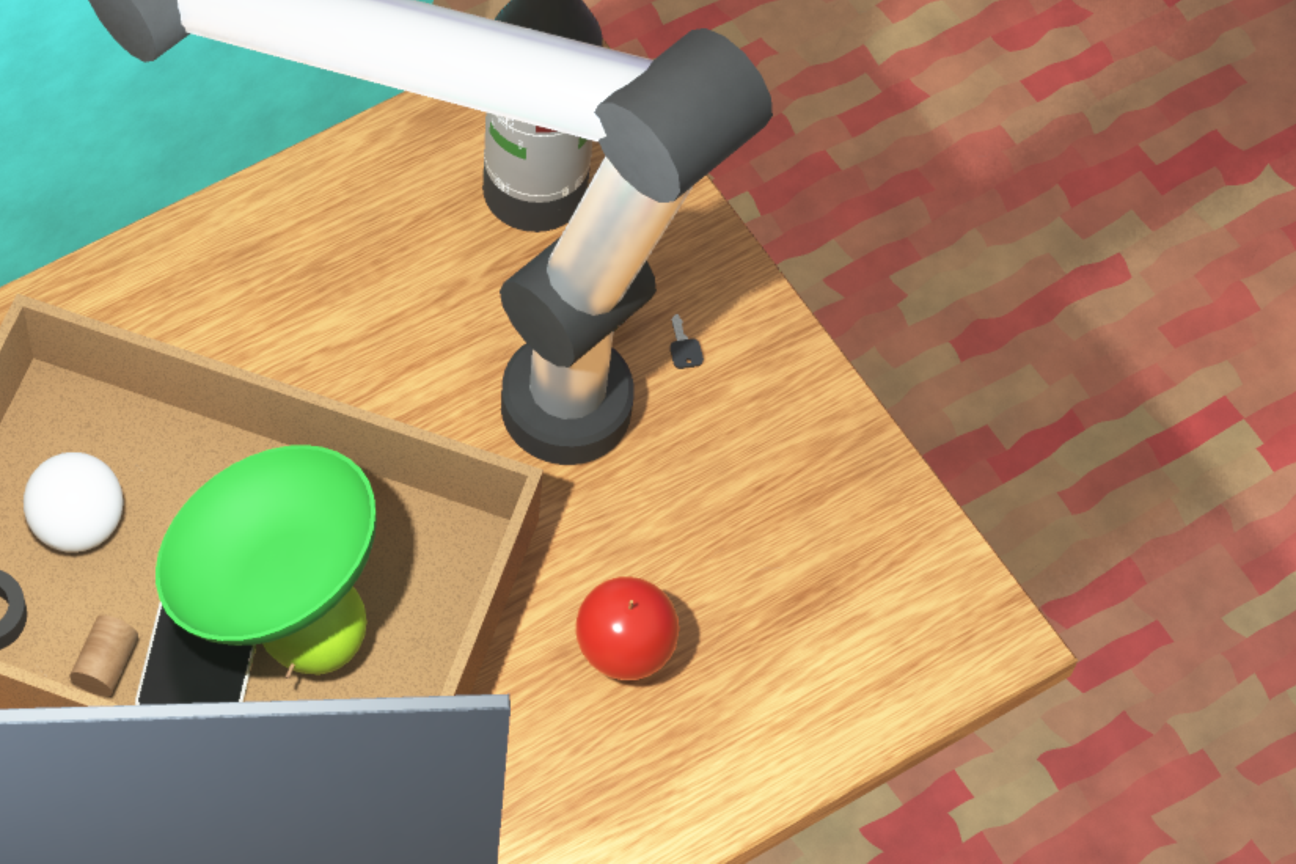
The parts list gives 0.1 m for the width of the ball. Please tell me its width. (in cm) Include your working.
Physical size = 10.0 cm (given)
There's nothing to calculate: the width is 10.0 cm.
